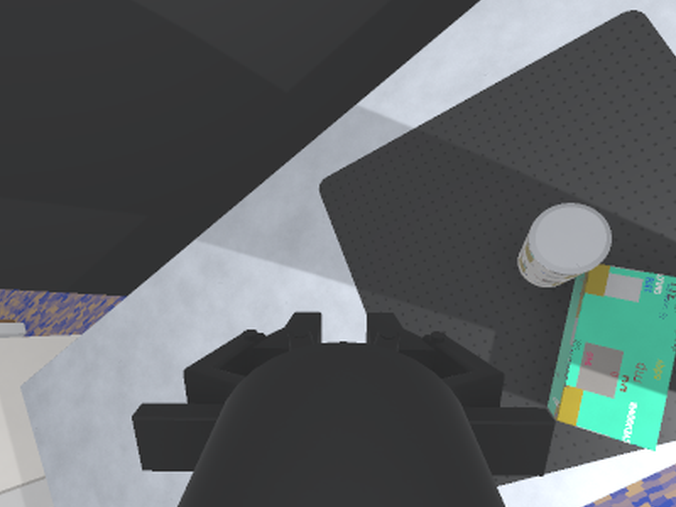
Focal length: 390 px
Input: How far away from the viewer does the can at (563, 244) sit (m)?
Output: 0.278 m or so.
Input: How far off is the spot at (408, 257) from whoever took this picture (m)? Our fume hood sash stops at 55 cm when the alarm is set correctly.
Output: Looks like 0.454 m.
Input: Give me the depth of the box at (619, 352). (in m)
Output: About 0.318 m from the camera.
